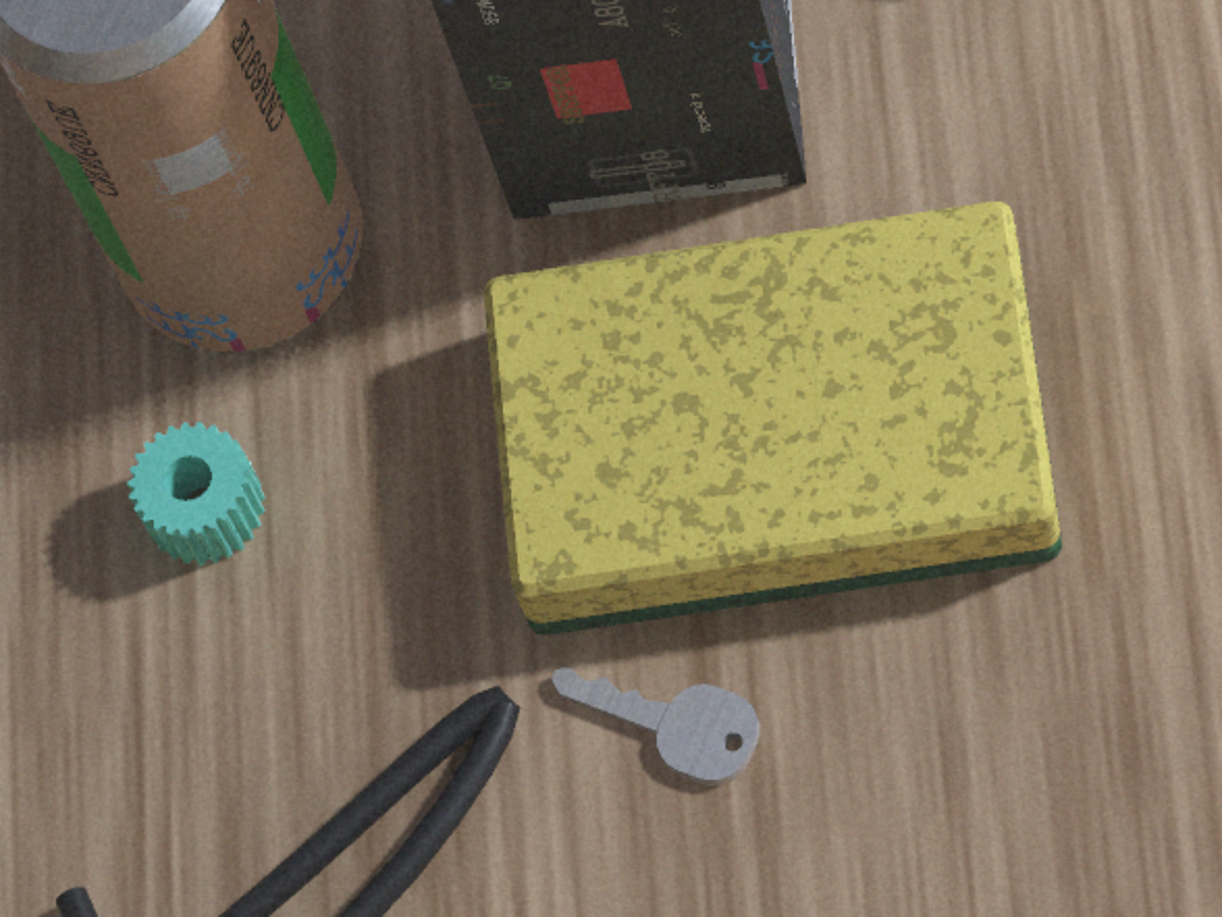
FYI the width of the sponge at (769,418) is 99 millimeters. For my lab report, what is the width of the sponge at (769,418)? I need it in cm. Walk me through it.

True span ≈ 9.9 cm (as stated)
There's nothing to calculate: the width is 9.9 cm.
